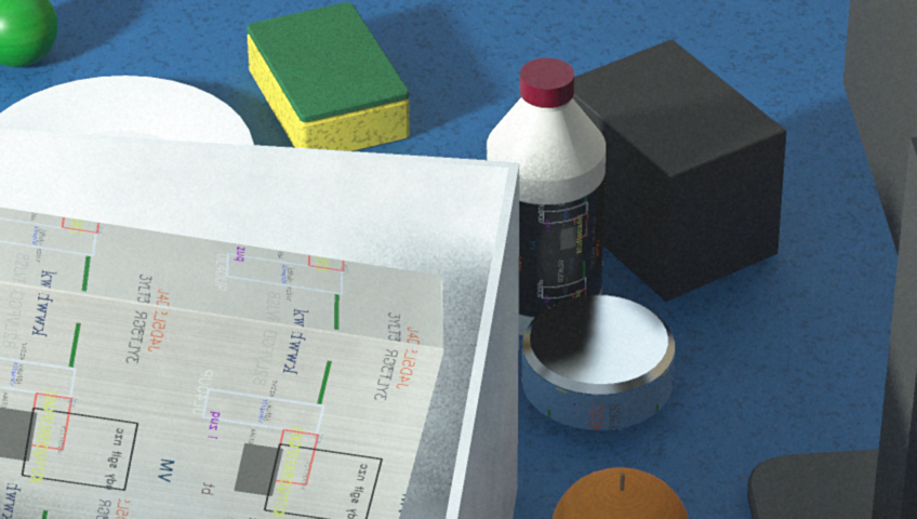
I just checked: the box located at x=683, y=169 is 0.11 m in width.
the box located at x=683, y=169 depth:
1.73 m
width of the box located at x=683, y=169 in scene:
0.11 m
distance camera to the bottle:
1.69 m
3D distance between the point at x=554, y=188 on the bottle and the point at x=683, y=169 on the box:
0.08 m
